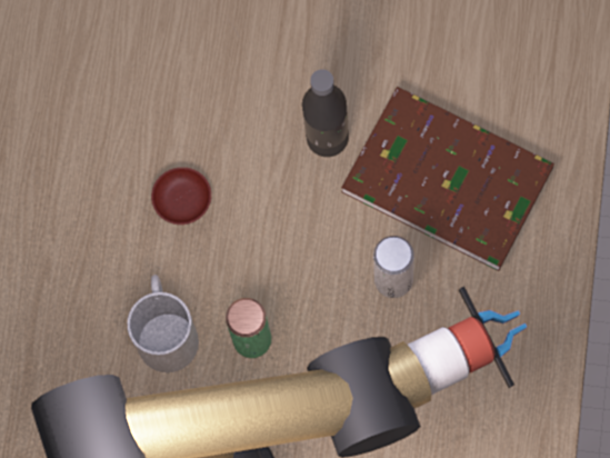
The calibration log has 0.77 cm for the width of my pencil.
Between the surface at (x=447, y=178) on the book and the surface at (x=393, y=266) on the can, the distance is 20 cm.
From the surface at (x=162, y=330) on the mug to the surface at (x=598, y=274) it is 100 cm.
